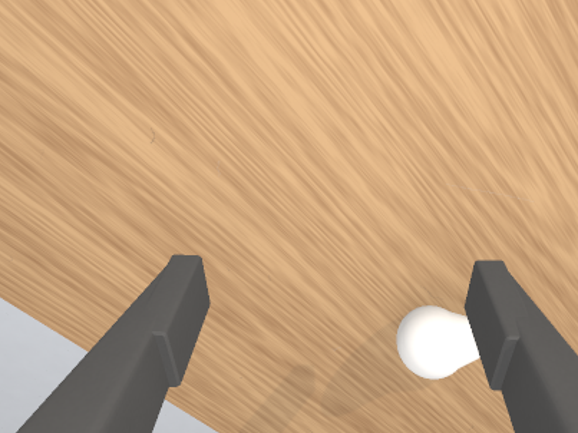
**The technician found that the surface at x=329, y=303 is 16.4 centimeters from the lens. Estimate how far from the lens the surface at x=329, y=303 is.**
16.4 centimeters

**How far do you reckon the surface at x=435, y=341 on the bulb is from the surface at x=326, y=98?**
8.8 centimeters

